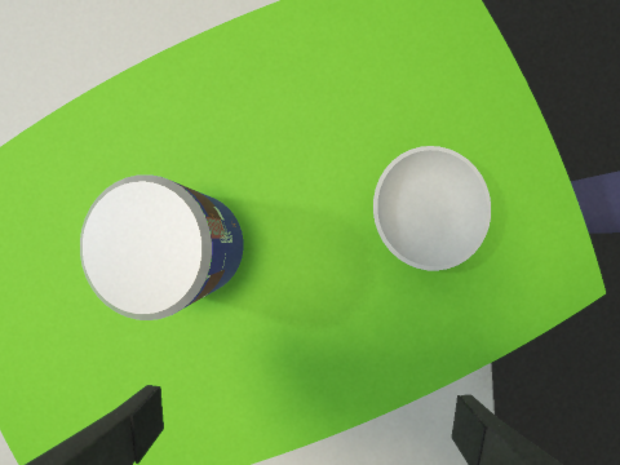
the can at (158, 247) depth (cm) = 19.8
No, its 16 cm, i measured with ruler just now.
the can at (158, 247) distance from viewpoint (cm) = 16
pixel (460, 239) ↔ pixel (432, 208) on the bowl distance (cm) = 2.5
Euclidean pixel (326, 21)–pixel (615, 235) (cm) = 97.9
